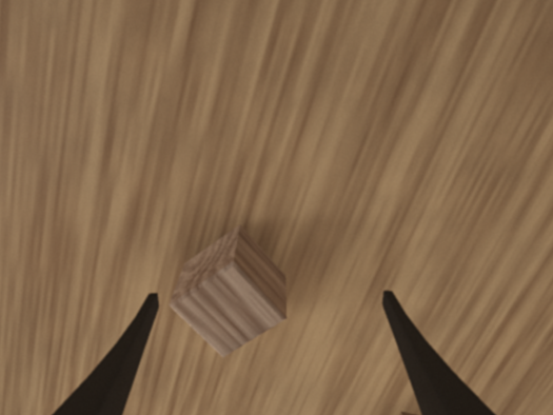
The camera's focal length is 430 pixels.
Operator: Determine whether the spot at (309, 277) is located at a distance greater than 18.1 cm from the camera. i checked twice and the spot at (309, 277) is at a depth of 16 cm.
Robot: No
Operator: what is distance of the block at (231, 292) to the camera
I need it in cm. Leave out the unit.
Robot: 13.1
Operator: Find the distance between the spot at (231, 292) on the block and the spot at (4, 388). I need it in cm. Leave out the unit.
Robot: 12.5
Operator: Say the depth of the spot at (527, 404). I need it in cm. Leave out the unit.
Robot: 18.5
